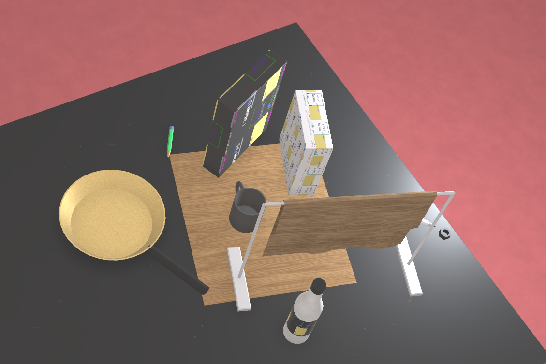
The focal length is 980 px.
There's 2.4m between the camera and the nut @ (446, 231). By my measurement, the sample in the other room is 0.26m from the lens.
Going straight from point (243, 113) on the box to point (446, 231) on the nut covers 0.6m.
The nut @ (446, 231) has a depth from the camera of 2.4m.
